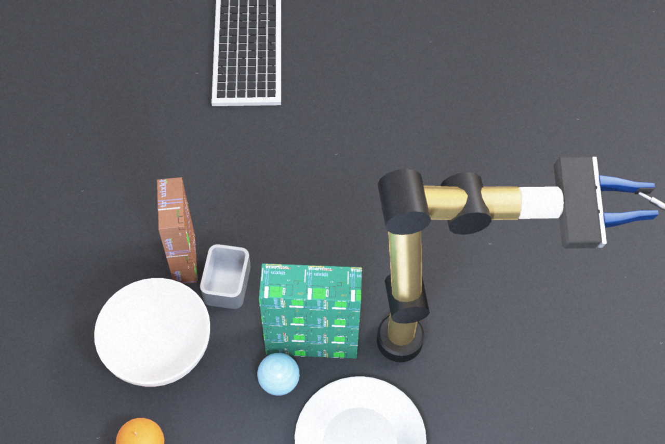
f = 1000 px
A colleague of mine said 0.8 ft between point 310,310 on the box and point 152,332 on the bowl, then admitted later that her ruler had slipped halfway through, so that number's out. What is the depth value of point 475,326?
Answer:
The camera is 5.5 ft from point 475,326.
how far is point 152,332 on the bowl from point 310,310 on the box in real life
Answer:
It's about 1 ft.
